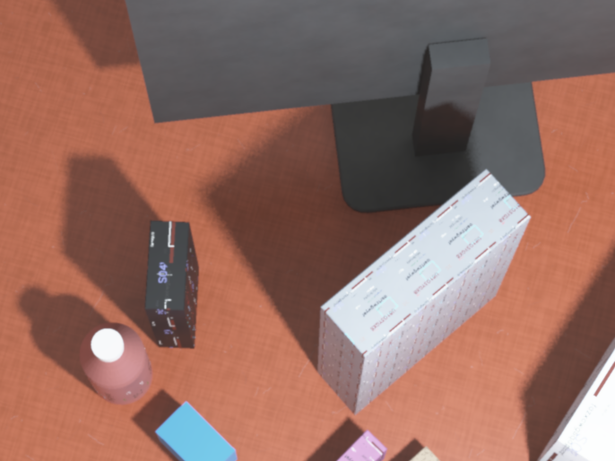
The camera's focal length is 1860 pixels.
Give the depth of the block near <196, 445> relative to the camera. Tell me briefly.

Looks like 6.1 feet.

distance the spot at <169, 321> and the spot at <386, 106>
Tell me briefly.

My estimate is 1.2 feet.

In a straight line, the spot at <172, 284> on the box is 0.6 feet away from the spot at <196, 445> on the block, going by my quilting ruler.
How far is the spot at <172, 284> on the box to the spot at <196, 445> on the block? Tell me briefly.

The stated value is 0.6 feet.

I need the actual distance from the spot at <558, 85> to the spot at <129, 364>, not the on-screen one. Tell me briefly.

It comes to 1.9 feet.

